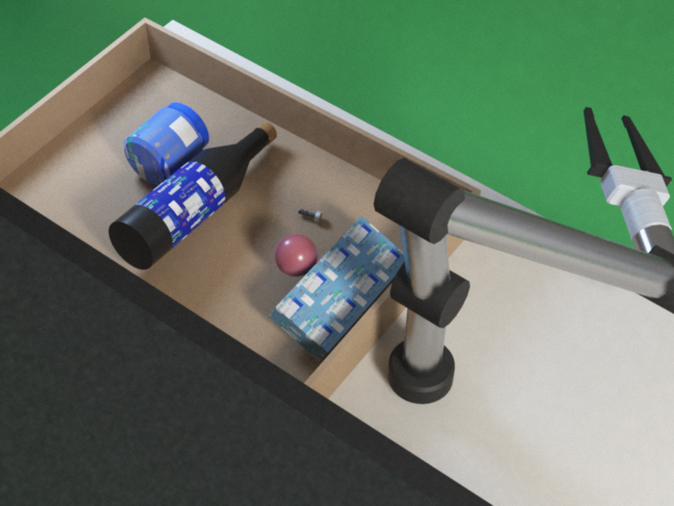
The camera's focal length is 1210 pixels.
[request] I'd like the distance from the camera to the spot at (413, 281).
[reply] 1.33m.
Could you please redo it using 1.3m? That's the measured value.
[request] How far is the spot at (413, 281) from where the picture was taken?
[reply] From what you told me, 1.3m.
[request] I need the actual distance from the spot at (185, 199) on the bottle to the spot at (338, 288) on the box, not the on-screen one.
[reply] I get 0.23m.
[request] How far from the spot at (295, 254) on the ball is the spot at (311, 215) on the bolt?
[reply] It comes to 0.13m.
